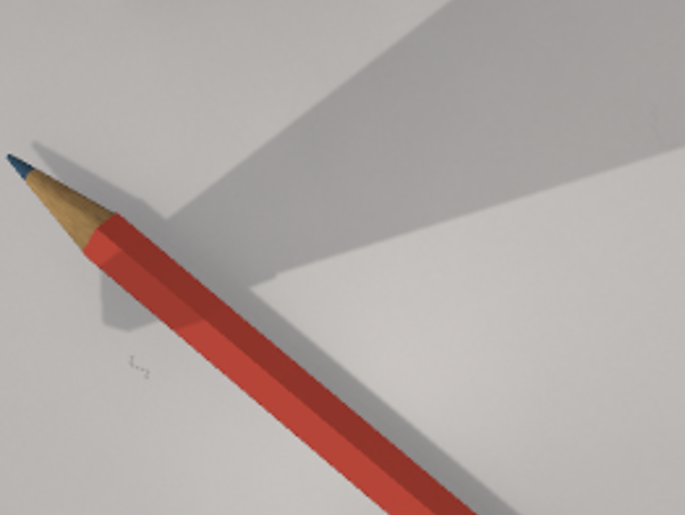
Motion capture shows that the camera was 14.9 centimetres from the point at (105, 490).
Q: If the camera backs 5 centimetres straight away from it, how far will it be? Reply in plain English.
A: It works out to 19.9 centimetres.
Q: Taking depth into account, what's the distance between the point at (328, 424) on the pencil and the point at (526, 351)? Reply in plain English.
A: Straight line: 2.5 centimetres.
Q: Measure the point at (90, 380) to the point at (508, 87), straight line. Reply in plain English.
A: I get 7 centimetres.
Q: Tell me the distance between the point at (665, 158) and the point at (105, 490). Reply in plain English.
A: Straight line: 8.8 centimetres.
